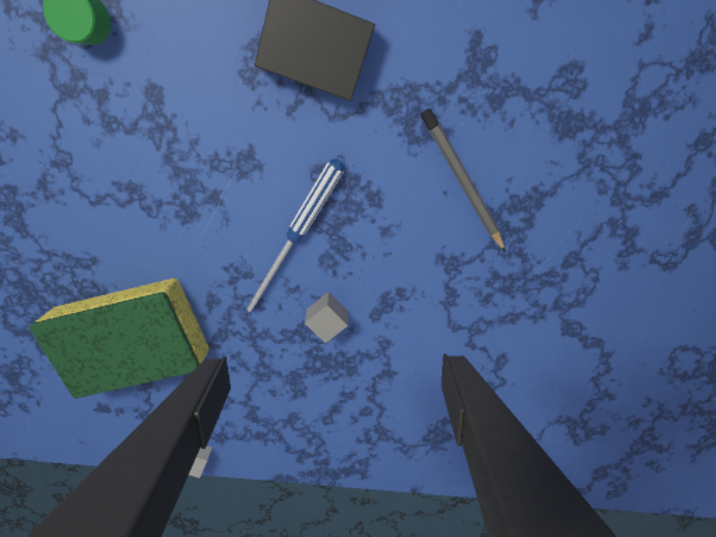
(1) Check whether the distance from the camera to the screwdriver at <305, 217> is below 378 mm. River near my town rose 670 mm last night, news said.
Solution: yes
